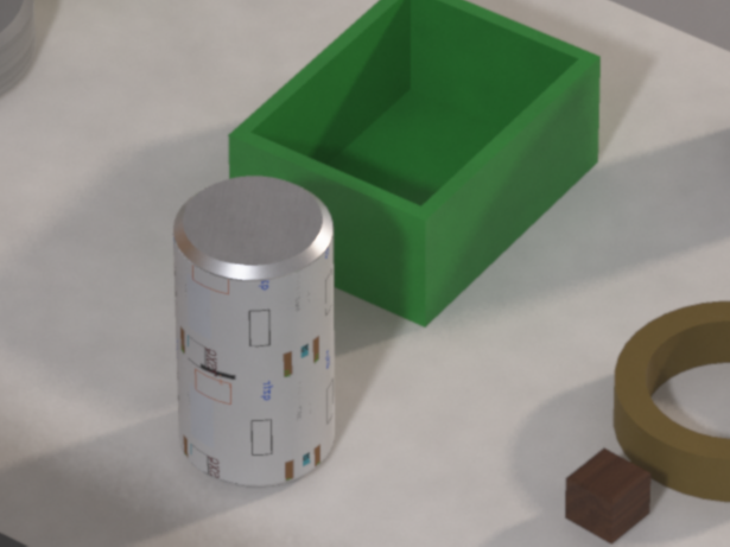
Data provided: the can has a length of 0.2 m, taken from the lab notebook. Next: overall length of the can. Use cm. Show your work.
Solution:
Physical span = 20.0 cm (given)
Answer: 20.0 cm
